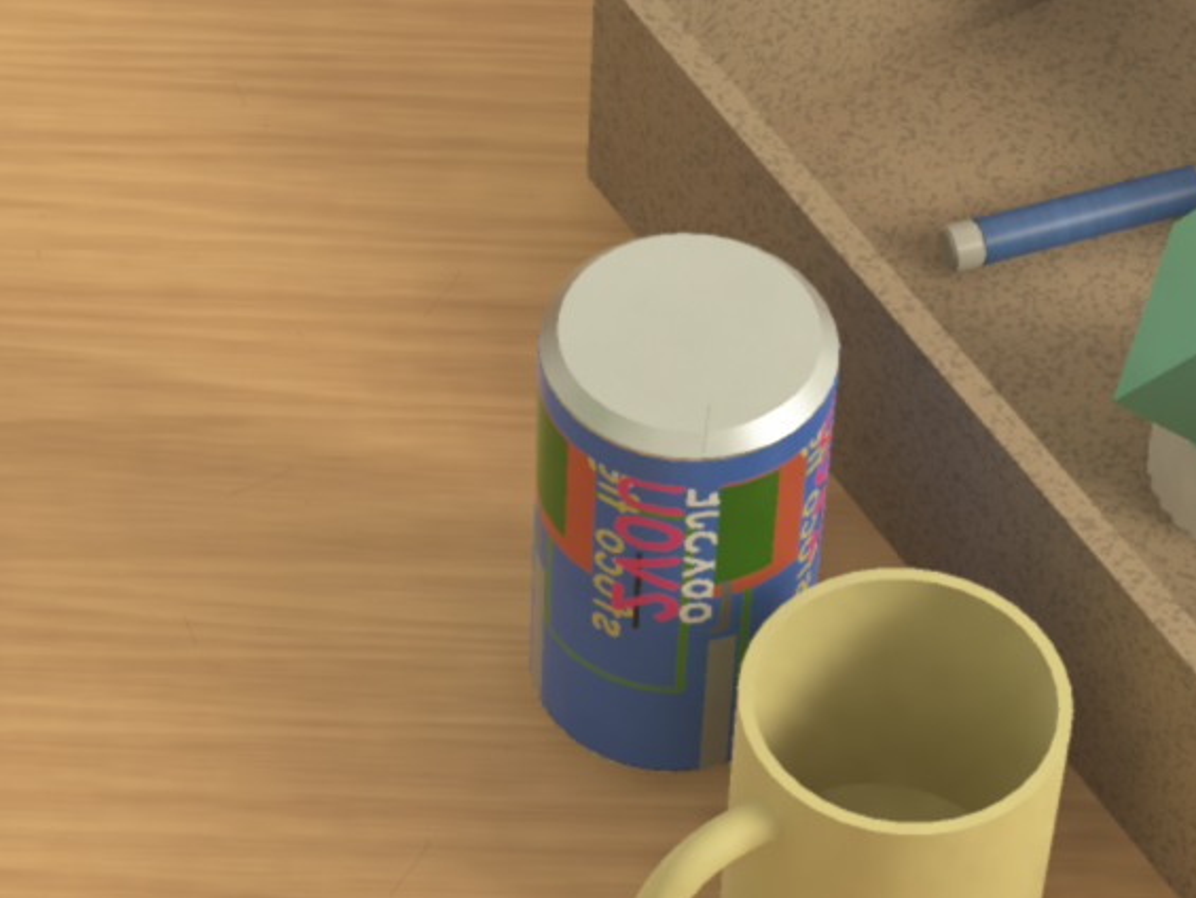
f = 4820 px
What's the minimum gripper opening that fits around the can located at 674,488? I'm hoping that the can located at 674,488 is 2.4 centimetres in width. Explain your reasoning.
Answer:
Depth ~ 107.9 cm
Edges: (533, 498), (821, 507)
Apparent span = sqrt((821 - 533)**2 + (507 - 498)**2) = 288 px
True span = depth * apparent span / focal length = 107.9 * 288 / 4820 = 6.4 cm
